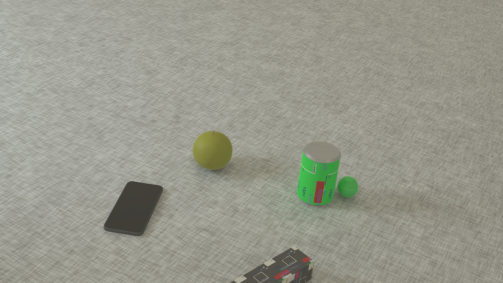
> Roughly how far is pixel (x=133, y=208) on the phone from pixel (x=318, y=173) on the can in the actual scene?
0.36 m
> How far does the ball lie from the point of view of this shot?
1.32 m
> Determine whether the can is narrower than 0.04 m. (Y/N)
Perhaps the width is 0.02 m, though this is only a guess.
N
